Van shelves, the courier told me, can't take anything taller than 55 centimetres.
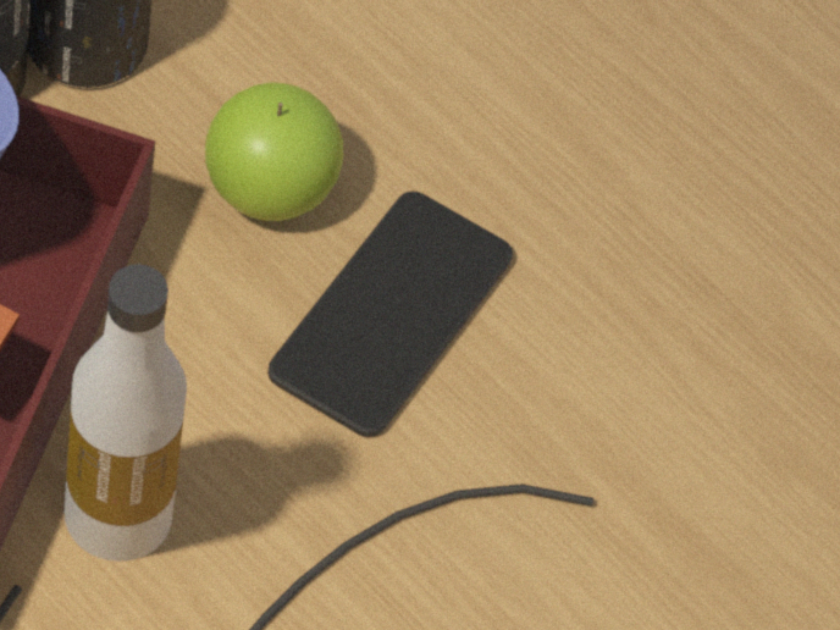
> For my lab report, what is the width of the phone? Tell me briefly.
8 centimetres, roughly.
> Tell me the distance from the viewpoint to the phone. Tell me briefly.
About 217 centimetres.
